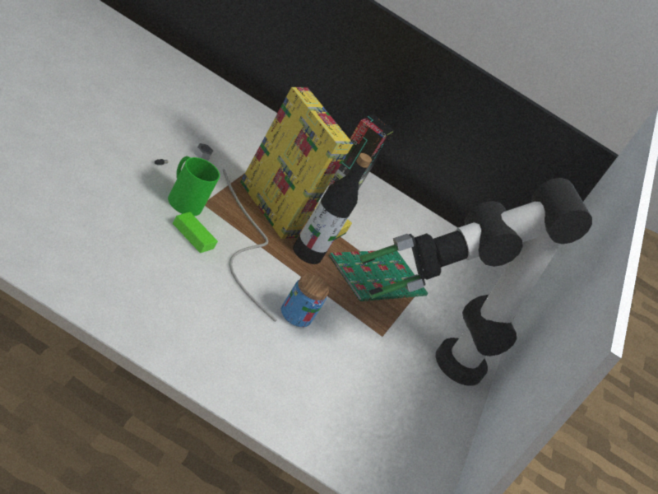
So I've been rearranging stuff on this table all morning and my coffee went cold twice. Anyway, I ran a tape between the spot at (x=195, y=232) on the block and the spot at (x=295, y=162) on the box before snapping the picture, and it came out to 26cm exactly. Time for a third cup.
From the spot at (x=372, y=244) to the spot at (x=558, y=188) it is 56cm.
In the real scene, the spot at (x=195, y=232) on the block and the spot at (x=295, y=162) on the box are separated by 26cm, point to point.
